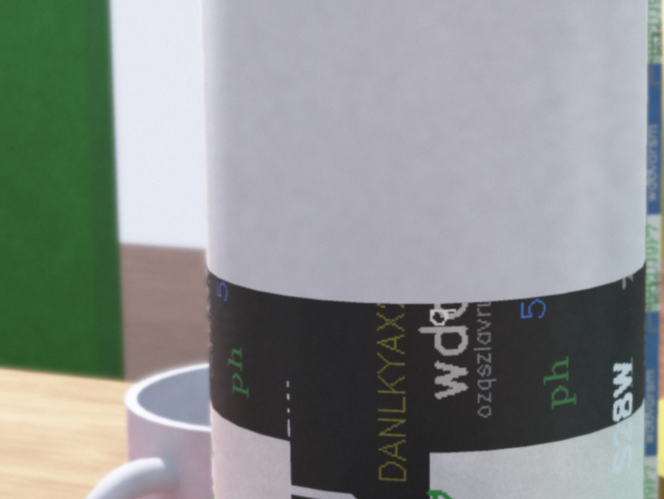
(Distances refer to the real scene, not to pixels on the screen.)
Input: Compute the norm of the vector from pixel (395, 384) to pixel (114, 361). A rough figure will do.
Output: about 260cm
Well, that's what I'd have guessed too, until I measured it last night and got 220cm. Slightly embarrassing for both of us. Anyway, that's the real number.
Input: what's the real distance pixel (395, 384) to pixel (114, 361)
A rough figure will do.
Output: 220cm
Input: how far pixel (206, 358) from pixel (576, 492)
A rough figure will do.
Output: about 355cm
